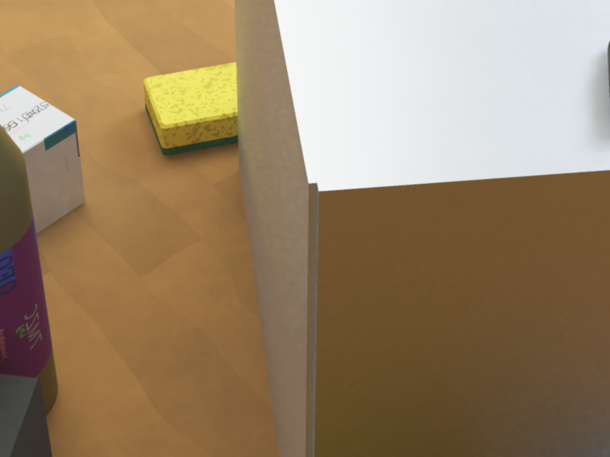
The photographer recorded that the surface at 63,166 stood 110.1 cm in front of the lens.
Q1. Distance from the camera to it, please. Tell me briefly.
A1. 110.1 cm, going by the figure you gave.

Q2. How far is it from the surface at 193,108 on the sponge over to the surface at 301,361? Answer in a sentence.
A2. It comes to 46.1 cm.

